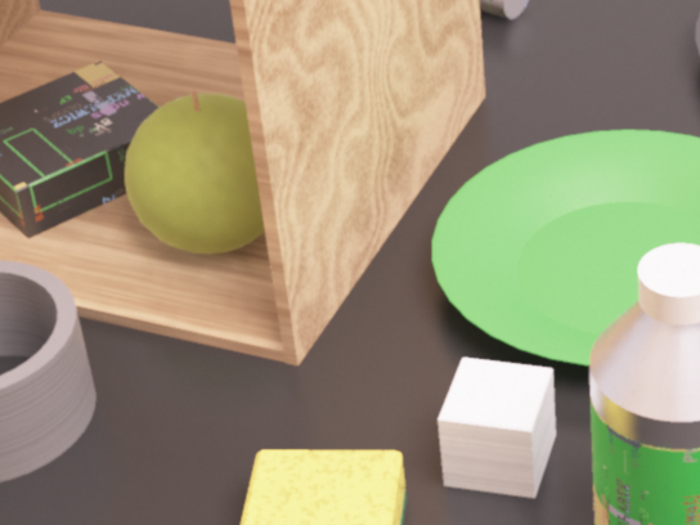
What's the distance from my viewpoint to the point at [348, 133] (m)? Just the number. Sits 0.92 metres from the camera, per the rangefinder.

0.92

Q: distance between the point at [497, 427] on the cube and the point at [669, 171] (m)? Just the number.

0.223

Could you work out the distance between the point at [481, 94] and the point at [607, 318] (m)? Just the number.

0.196

